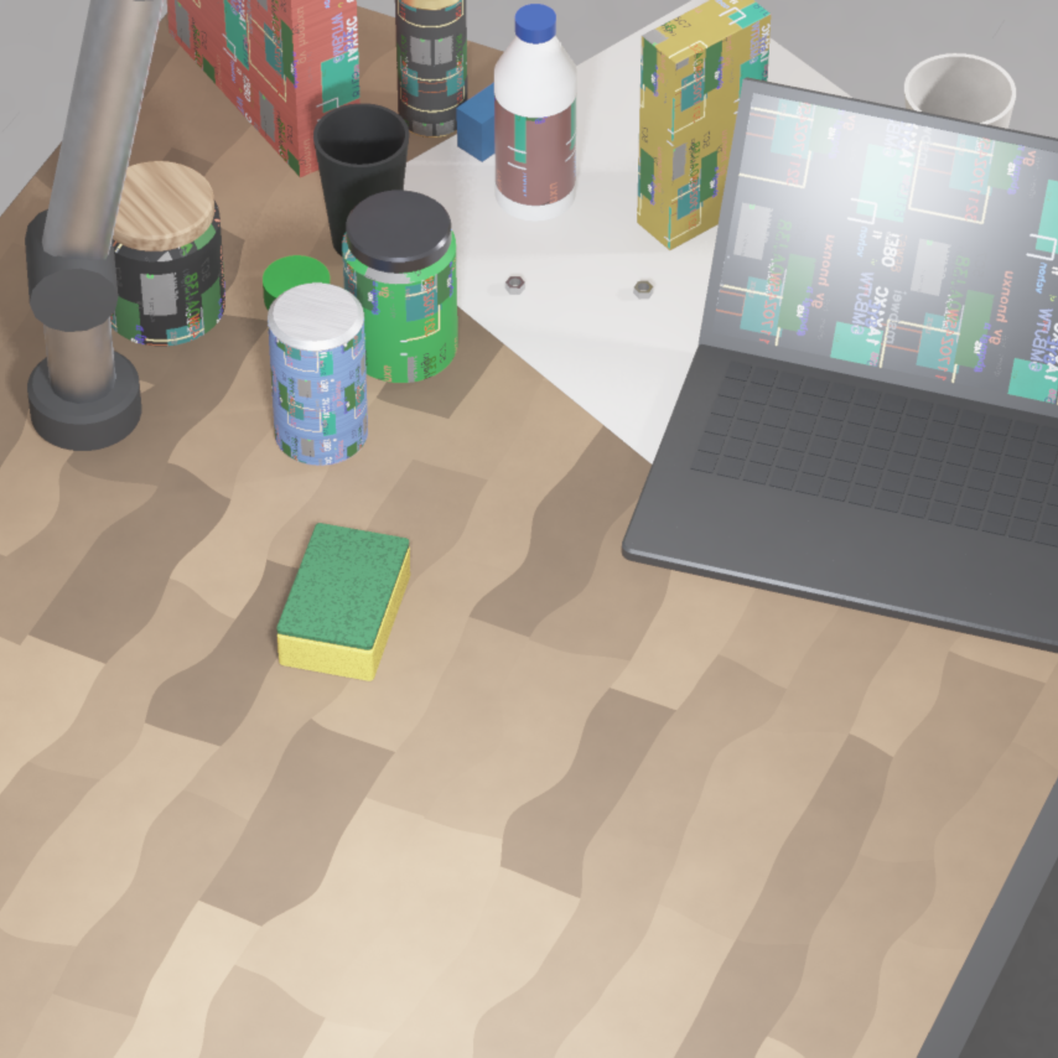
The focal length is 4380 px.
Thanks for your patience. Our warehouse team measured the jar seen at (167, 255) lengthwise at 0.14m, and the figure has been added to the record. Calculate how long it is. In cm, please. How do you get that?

Actual size = 14.0 cm (your figure)
There's nothing to calculate: the length is 14.0 cm.
